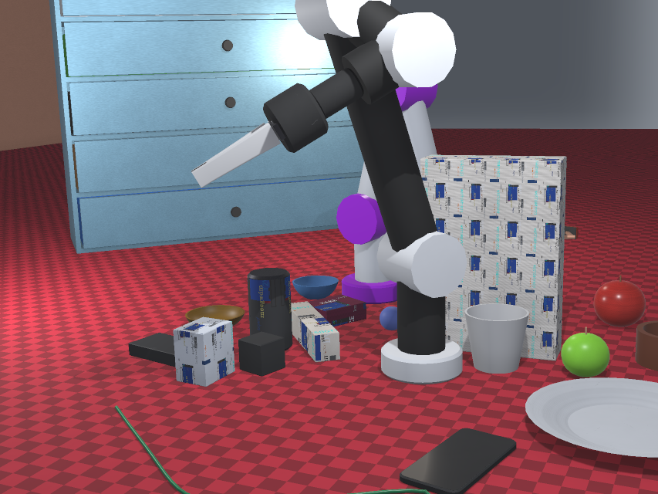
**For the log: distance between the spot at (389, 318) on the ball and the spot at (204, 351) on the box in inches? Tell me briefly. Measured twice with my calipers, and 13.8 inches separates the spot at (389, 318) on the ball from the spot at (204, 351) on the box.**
Straight line: 13.8 inches.

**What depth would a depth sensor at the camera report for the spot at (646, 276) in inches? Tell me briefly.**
67.6 inches.

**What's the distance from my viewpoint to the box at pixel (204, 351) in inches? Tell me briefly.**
Depth: 46.1 inches.

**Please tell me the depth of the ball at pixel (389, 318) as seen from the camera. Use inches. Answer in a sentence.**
It's 54.8 inches away.

